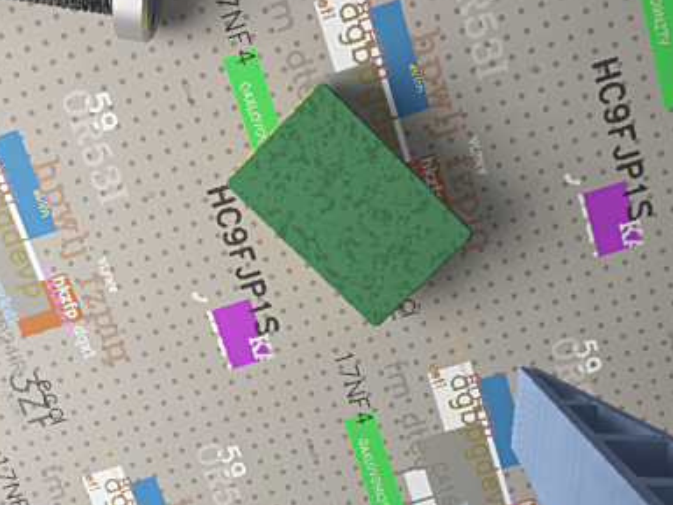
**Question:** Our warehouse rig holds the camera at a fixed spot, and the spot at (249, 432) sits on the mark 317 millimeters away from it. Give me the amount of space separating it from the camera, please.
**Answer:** 317 millimeters

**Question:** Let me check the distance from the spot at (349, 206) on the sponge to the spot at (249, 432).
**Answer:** 110 millimeters

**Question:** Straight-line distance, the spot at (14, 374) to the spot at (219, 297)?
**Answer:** 91 millimeters

